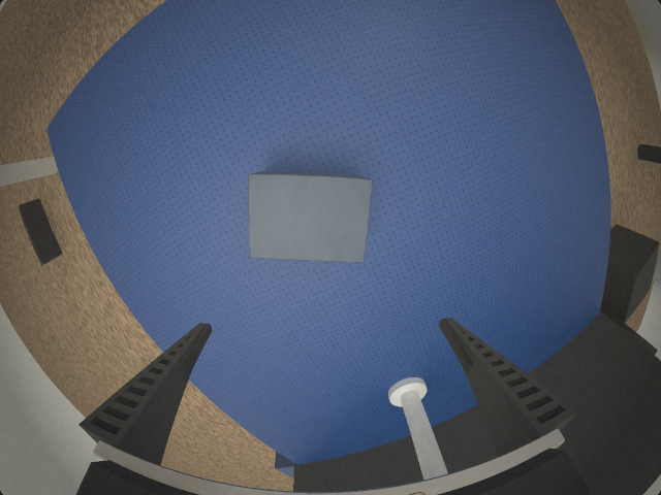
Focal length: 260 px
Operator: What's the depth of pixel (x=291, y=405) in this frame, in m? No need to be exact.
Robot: roughly 0.51 m
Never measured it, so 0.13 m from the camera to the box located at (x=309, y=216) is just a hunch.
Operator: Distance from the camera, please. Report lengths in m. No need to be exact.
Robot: roughly 0.28 m
